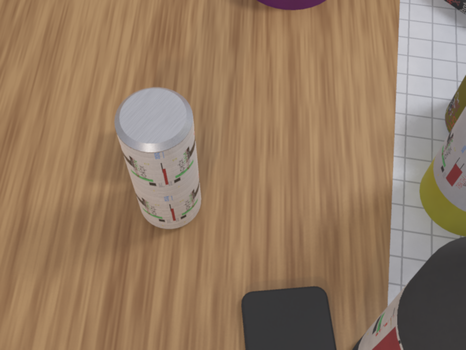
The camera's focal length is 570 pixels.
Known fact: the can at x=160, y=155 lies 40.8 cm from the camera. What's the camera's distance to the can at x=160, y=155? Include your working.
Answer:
Depth ≈ 40.8 cm (from the question)
Answer: 40.8 cm
